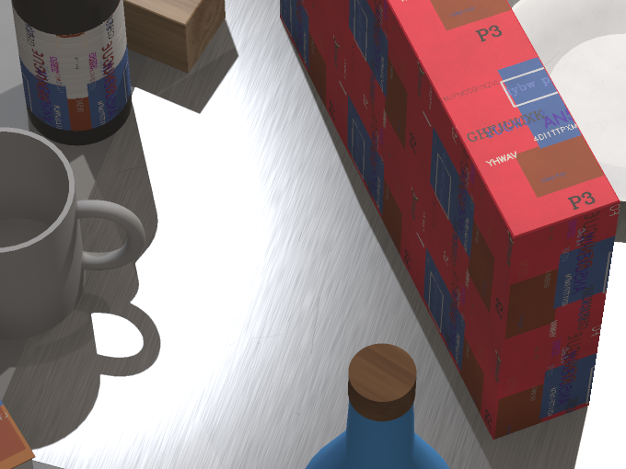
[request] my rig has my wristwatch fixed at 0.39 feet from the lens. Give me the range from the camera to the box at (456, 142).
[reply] It's 4.8 feet away.
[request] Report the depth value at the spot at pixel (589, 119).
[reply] 5.6 feet from the camera.
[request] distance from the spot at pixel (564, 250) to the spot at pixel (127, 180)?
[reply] That's roughly 1.1 feet.
